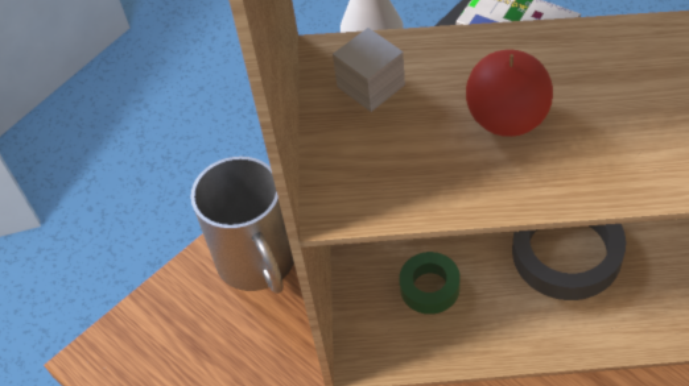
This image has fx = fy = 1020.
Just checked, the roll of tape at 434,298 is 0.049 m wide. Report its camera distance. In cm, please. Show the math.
Actual span ≈ 4.9 cm (given)
Opposite edges: (400, 283), (459, 283)
Apparent span = 459 − 400 = 59 px
Distance from the camera = focal length × actual span ÷ apparent span = 1020 × 4.9 ÷ 59 = 84.7 cm
